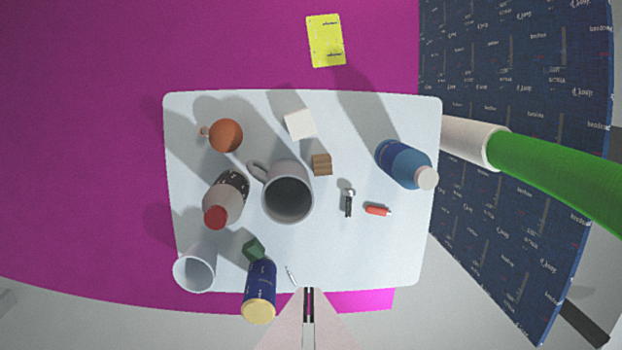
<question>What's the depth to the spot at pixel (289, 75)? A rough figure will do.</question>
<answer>It's about 0.47 m away.</answer>
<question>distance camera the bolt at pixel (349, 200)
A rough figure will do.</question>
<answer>0.52 m.</answer>
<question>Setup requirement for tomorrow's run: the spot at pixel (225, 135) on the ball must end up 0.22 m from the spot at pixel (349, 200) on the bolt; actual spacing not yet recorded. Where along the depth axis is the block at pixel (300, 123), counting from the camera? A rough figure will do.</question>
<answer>0.45 m or so.</answer>
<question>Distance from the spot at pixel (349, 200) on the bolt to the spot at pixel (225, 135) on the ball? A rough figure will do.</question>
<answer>Close to 0.23 m.</answer>
